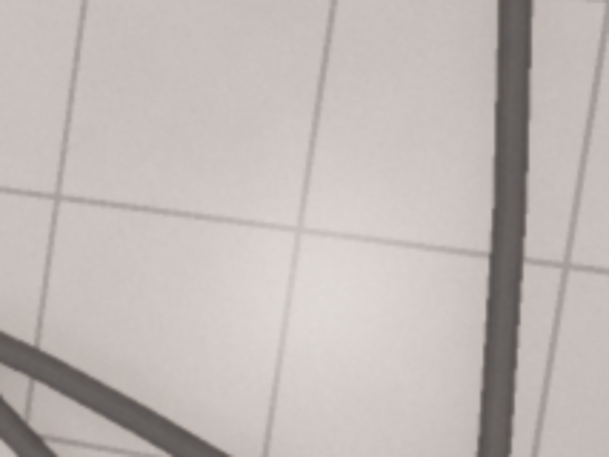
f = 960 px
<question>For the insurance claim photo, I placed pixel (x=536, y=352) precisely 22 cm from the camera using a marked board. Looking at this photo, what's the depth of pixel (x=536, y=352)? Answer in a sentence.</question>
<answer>Relative to the camera, pixel (x=536, y=352) sits at a depth of 22 cm.</answer>
